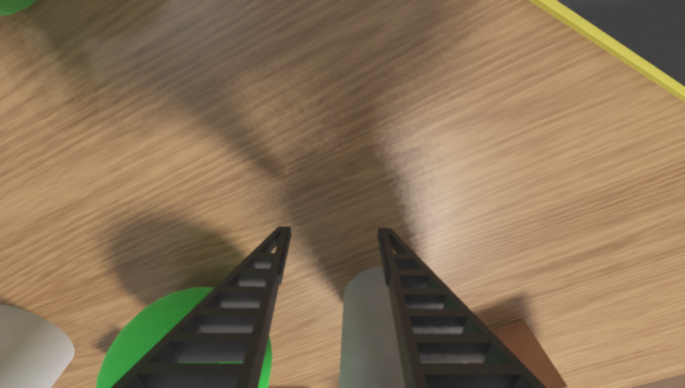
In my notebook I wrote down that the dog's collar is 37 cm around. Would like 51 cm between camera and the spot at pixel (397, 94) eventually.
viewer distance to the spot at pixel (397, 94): 12 cm
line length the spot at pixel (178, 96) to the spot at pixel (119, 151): 4 cm
